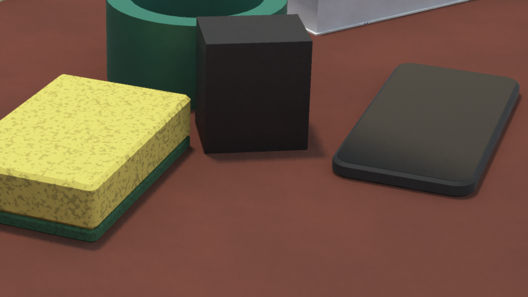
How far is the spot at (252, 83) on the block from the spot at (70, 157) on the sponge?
10.8 cm
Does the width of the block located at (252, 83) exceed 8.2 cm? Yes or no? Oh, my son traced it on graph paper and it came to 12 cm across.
Yes
